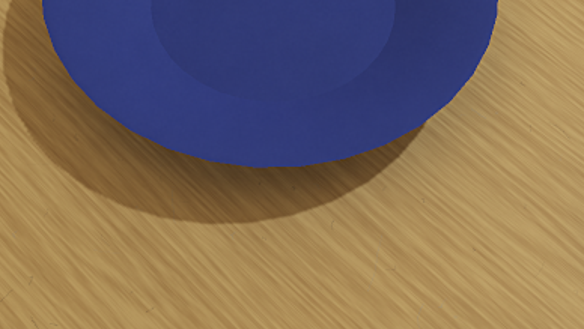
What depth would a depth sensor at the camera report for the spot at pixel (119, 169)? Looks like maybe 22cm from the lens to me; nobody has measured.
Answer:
Approx. 28cm
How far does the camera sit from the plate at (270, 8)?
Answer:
Approx. 31cm
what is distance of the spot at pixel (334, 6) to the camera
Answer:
Approx. 31cm
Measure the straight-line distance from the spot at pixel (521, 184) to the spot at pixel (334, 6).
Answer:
Approx. 10cm
